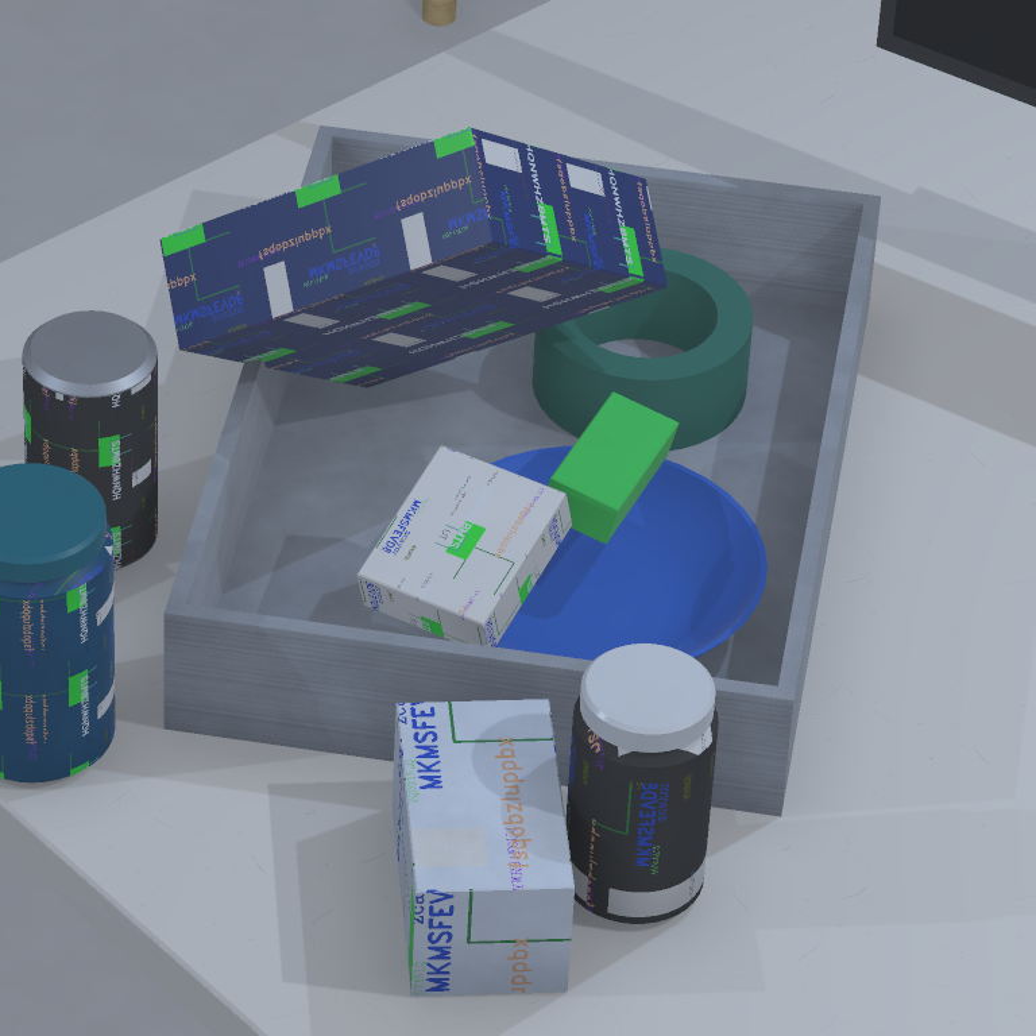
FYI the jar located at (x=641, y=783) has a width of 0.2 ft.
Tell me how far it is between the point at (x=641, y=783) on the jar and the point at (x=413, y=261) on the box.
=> roughly 0.9 ft
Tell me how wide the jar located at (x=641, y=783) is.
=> 0.2 ft
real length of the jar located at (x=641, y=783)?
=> roughly 0.4 ft
